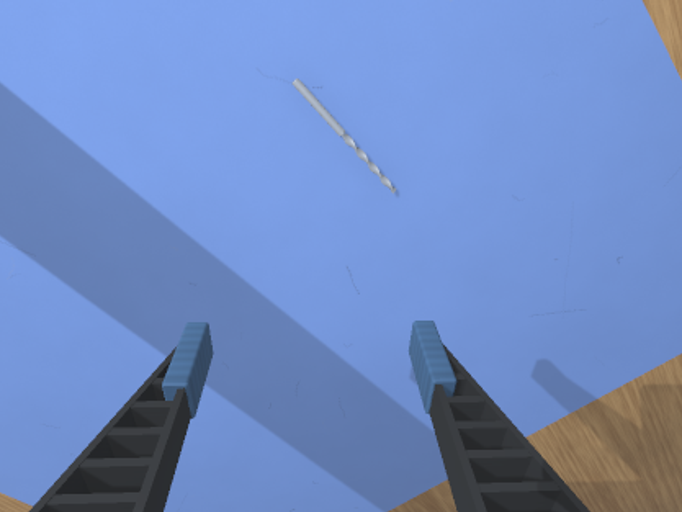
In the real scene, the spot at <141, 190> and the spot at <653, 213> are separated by 222mm, point to point.
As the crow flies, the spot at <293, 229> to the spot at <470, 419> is 113mm.
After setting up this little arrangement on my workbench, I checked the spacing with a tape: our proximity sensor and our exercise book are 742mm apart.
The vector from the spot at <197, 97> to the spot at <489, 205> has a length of 127mm.
